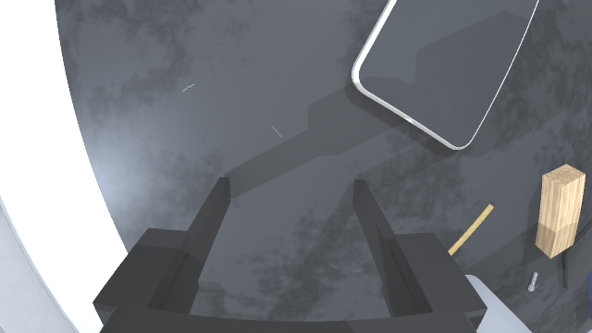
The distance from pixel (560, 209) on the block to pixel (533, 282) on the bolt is 89 mm.
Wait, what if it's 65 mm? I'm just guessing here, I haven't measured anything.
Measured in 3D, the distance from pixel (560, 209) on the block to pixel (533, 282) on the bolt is 89 mm.
